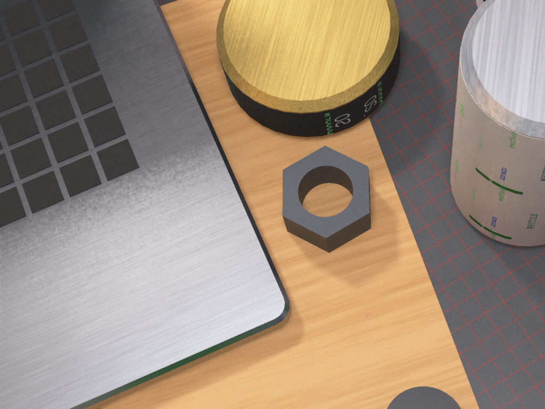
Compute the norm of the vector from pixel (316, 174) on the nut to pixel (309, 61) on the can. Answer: ~2 inches
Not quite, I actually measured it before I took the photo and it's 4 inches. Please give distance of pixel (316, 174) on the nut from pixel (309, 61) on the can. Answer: 4 inches
